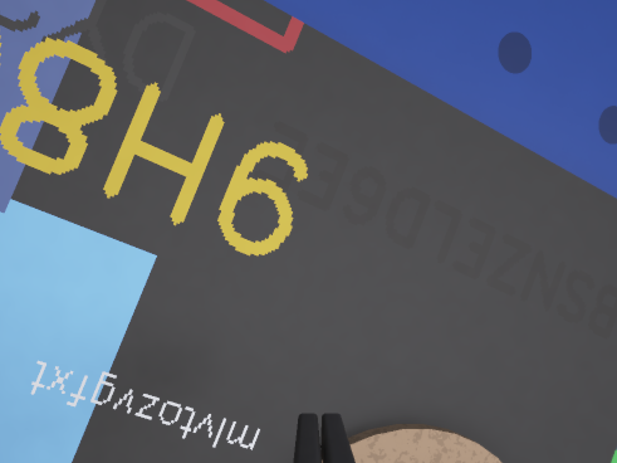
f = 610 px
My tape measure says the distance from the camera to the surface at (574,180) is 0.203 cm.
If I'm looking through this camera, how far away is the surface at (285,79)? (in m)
0.164 meters
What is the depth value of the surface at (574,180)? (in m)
About 0.203 meters, going by the photo. Is 0.203 cm a typo?
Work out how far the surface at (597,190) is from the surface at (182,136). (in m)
0.137 meters
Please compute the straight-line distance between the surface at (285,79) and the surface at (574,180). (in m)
0.102 meters
